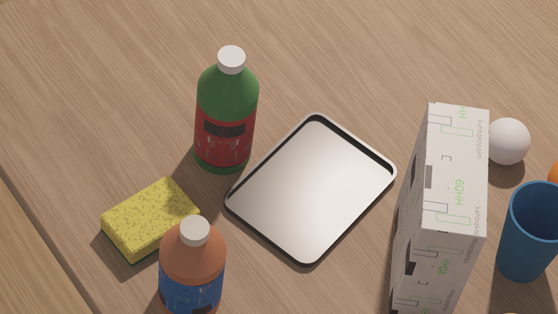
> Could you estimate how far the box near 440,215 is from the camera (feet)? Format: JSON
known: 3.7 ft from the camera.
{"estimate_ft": 3.7}
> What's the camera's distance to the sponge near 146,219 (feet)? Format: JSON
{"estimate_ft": 4.2}
